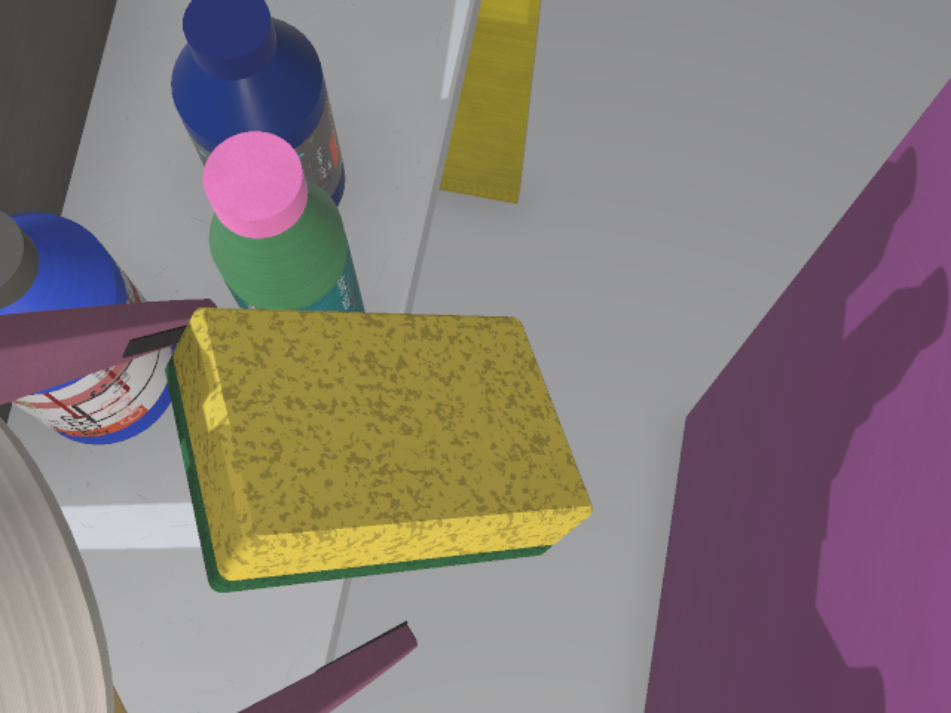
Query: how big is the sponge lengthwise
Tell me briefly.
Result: The longest visible dimension of the sponge is 9.8 centimetres.
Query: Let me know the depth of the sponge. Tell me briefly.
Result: Measured from the camera, the sponge is 26.3 centimetres away.
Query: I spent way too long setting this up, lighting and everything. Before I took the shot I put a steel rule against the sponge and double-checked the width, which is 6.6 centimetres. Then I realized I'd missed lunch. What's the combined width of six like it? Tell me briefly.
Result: It works out to 39.6 centimetres.
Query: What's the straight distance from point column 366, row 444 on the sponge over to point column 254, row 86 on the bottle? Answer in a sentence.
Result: The 3D distance between point column 366, row 444 on the sponge and point column 254, row 86 on the bottle comes to 18.2 centimetres.
